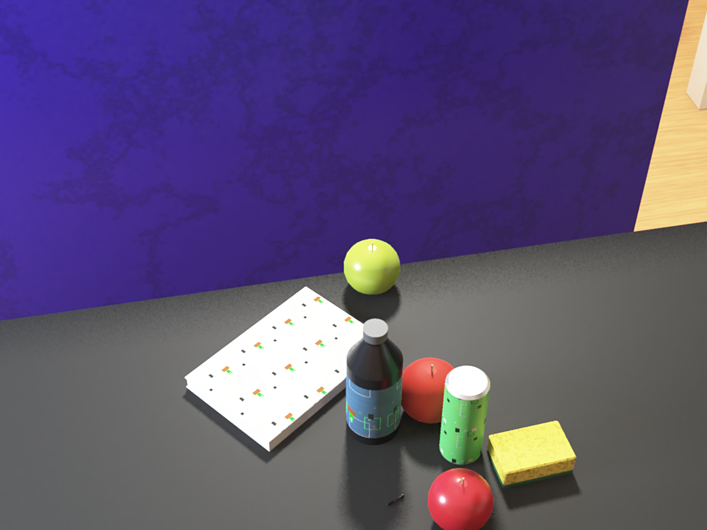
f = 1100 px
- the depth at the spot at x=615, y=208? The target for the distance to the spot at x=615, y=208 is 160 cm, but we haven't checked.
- 205 cm
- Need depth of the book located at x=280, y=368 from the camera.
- 146 cm
